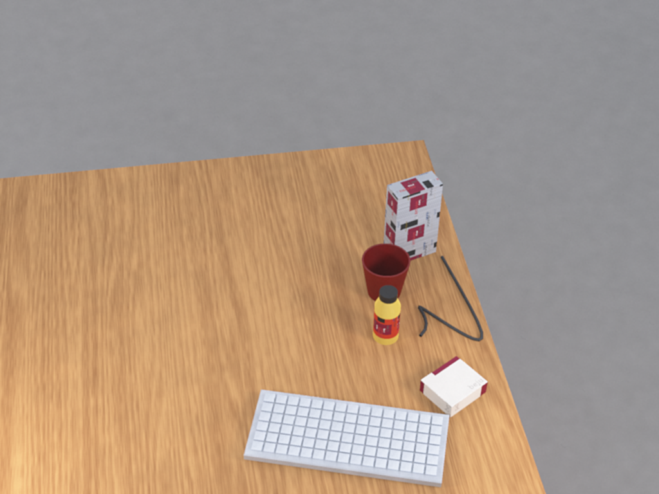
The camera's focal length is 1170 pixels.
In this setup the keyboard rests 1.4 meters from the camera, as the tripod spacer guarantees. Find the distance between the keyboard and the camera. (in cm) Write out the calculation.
Distance ≈ 140.0 cm (from the question)
So the depth is 140.0 cm.
